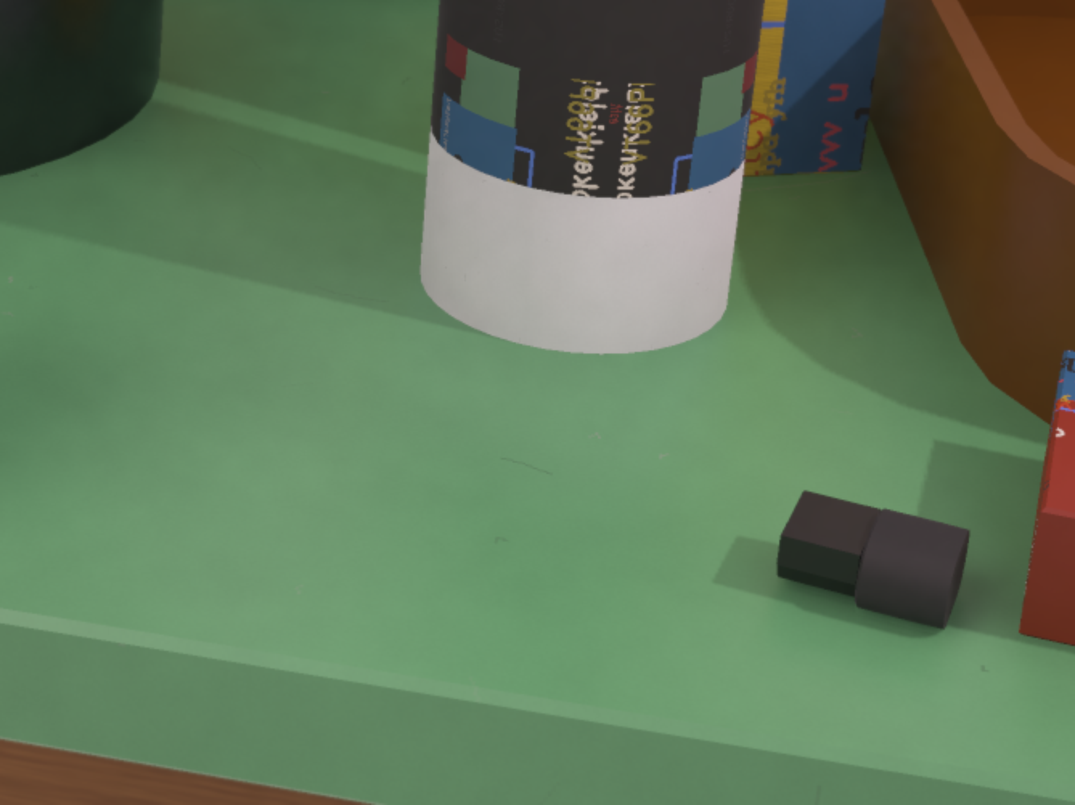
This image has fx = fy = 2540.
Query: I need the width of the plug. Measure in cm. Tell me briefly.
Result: I'd put it at 2 cm.
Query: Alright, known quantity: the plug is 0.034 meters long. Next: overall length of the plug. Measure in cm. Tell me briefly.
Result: It's 3.4 cm, as stated.
